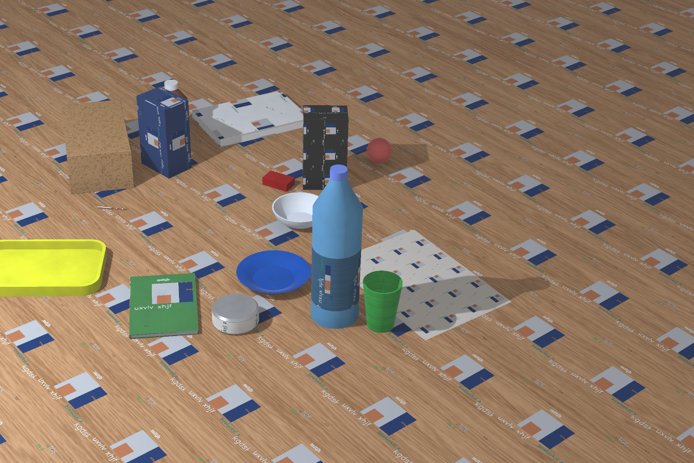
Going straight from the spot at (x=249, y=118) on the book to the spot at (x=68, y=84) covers 0.5 meters.
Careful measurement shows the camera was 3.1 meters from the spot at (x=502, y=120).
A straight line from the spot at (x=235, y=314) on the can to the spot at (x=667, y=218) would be 1.05 meters long.
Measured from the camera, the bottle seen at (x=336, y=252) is 2.24 meters away.
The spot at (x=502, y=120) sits 3.1 meters from the camera.
